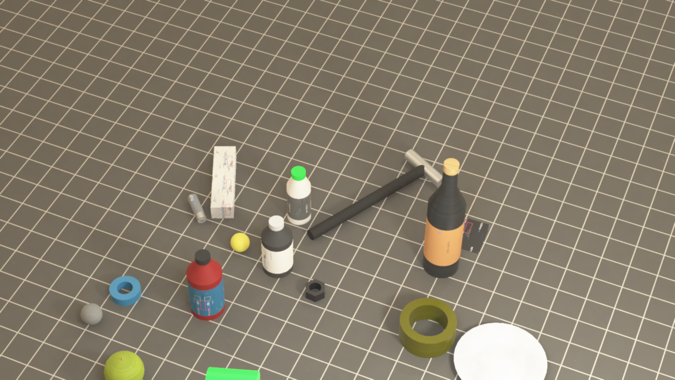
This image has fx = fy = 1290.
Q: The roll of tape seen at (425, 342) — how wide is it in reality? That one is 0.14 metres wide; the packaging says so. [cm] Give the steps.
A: True size: about 14.0 cm (from the question)
Answer: 14.0 cm
